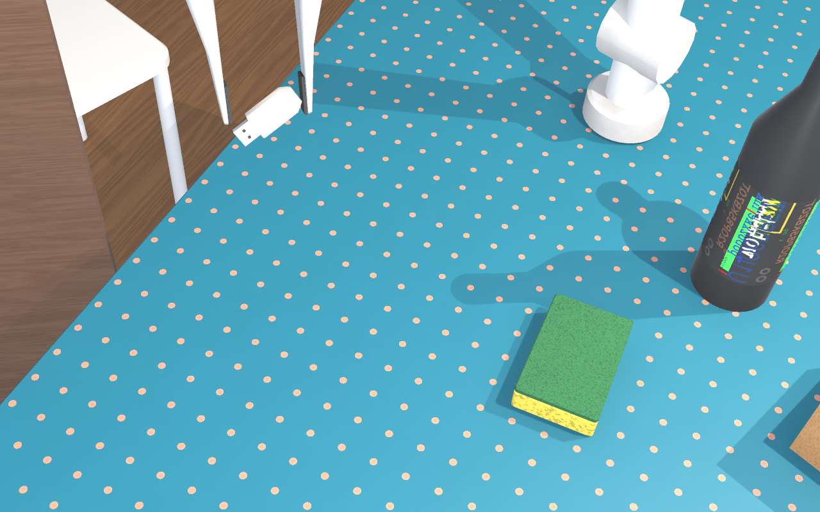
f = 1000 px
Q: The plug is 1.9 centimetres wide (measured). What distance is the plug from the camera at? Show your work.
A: Real size = 1.9 cm (as stated)
Opposite edges: (257, 103), (276, 128)
Size in pixels = √((276 − 257)² + (128 − 103)²) = 31 px
Depth = focal length × real size / size in pixels = 1000 × 1.9 / 31 = 61.3 cm
